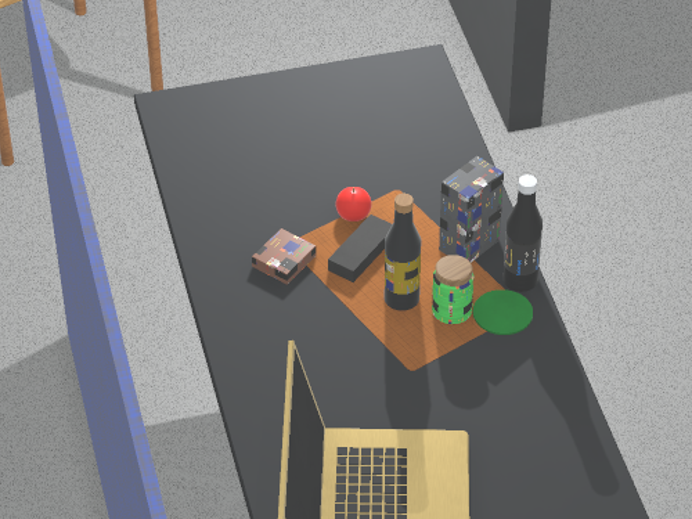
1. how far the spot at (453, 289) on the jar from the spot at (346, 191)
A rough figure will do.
approx. 1 foot
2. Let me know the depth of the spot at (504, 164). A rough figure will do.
approx. 16 feet
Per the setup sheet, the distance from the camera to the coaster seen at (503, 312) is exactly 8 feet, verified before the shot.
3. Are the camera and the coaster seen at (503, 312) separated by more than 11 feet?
no
